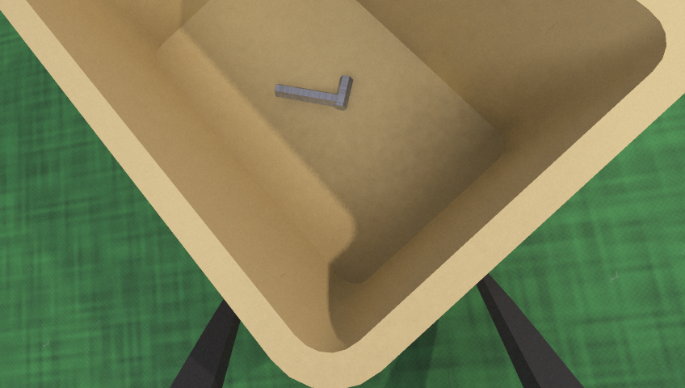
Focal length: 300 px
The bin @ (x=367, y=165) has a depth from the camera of 151 millimetres.
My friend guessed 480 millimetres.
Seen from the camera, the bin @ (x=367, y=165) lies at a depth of 151 millimetres.
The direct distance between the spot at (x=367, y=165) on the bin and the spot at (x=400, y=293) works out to 88 millimetres.
